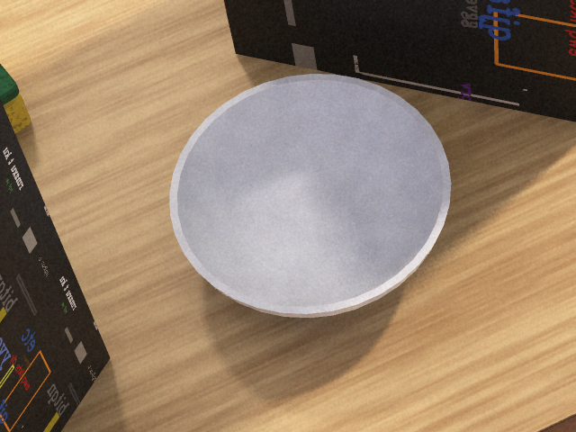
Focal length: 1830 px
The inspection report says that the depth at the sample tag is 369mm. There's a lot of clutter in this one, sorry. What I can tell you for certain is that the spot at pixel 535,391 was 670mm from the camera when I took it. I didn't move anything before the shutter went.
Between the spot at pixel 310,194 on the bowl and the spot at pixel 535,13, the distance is 115mm.
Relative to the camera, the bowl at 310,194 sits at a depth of 720mm.
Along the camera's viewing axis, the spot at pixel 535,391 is 670mm out.
